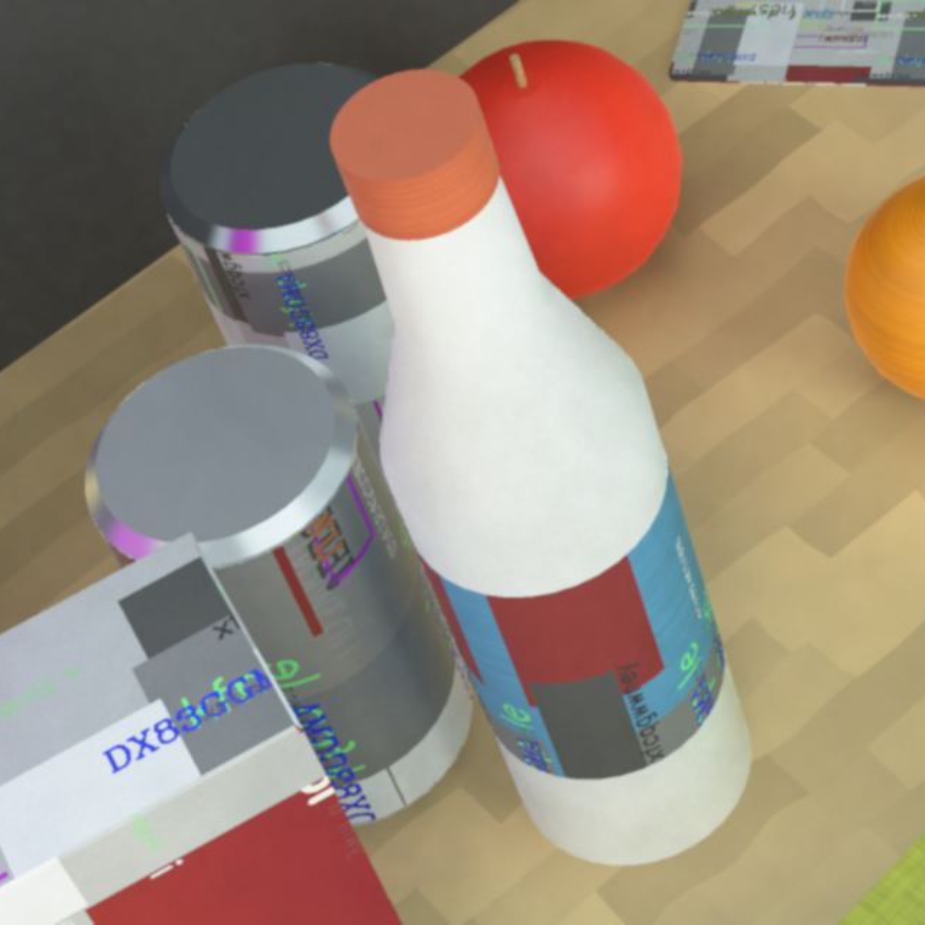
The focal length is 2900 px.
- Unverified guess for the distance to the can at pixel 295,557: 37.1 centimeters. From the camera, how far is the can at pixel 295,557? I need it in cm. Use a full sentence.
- The z-distance from the camera to the can at pixel 295,557 is 65.8 centimeters.
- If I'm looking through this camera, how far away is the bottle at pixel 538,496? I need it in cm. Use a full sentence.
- Relative to the camera, the bottle at pixel 538,496 sits at a depth of 60.8 centimeters.
